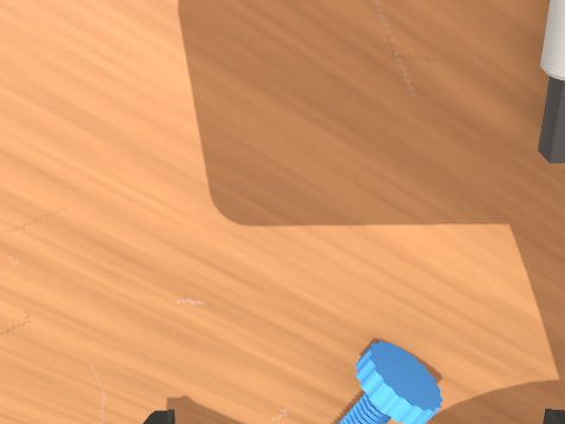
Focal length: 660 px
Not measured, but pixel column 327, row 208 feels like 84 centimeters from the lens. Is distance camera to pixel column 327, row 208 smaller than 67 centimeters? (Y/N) Y
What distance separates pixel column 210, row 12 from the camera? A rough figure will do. Approx. 8 centimeters
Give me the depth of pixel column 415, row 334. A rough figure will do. Approx. 11 centimeters
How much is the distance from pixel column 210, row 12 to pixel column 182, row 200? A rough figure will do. Approx. 3 centimeters
